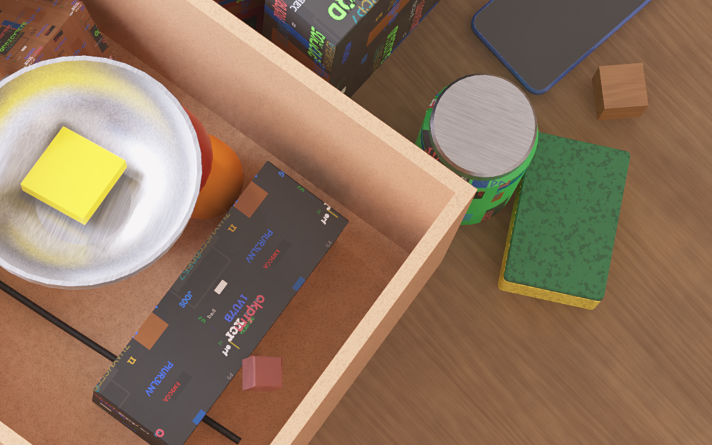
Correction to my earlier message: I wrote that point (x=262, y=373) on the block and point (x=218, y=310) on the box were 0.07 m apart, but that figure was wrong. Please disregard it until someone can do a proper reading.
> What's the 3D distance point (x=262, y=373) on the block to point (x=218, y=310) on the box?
0.06 m
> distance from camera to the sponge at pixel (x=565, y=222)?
1.65 m
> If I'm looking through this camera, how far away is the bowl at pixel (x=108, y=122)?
1.53 m
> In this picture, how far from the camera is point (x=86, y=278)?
1.48 m
